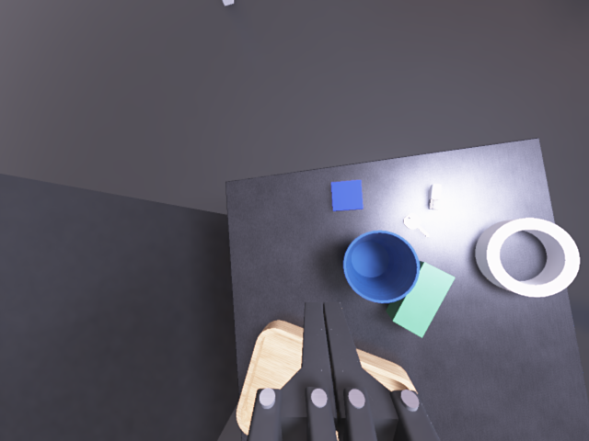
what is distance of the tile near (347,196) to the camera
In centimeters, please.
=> 34.2 cm
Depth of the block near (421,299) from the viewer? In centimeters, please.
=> 28.6 cm
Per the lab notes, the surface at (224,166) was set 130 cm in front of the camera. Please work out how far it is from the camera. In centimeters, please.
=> 130 cm
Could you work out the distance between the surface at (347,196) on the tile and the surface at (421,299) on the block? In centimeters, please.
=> 17.2 cm
